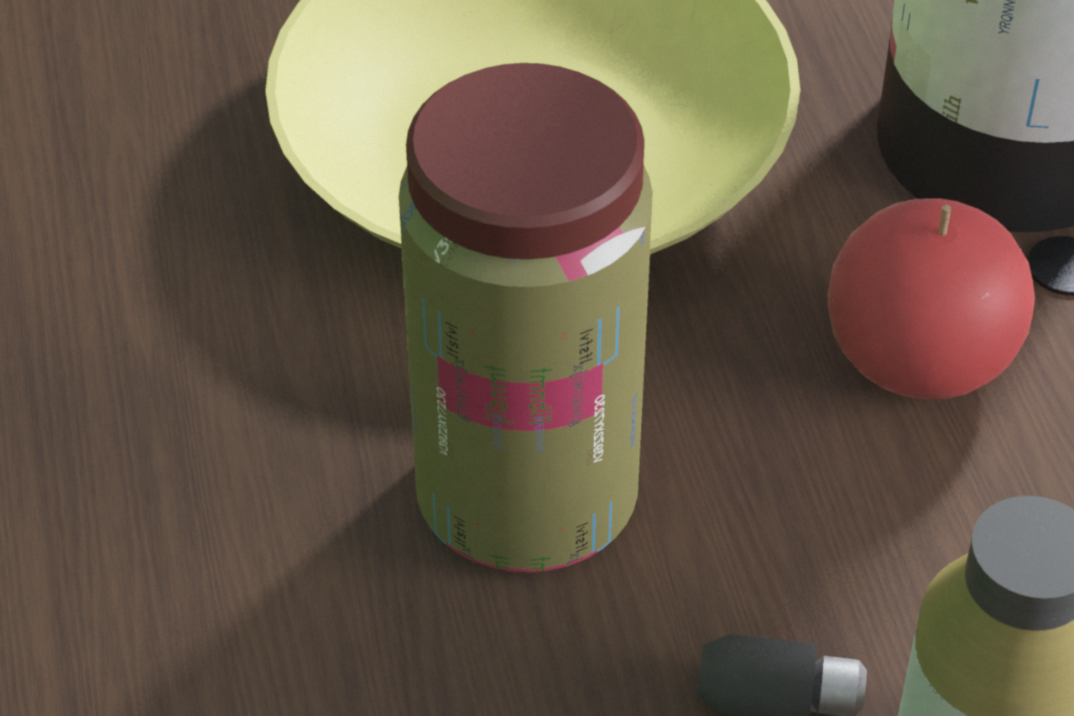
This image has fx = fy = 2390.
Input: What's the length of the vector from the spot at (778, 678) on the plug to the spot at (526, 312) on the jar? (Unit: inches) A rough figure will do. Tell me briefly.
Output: 5 inches
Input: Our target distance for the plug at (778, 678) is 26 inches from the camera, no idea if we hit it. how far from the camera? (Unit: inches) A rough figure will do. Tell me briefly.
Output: Close to 25 inches.
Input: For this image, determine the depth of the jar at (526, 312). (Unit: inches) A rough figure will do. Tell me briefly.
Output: Roughly 23 inches from the viewpoint.
